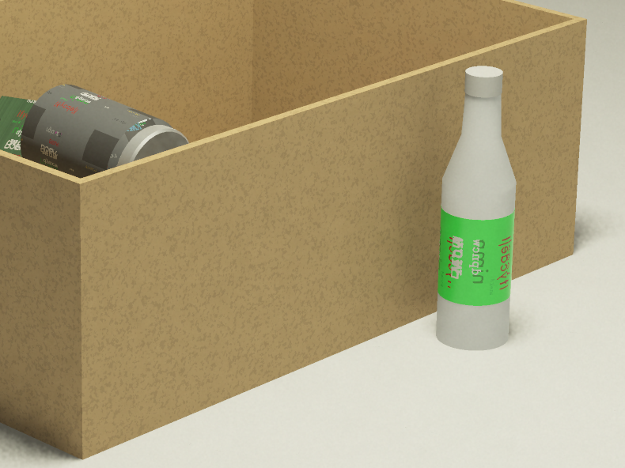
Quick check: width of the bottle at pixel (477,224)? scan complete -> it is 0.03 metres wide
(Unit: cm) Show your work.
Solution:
Physical size ≈ 3.0 cm, as given
There's nothing to calculate: the width is 3.0 cm.
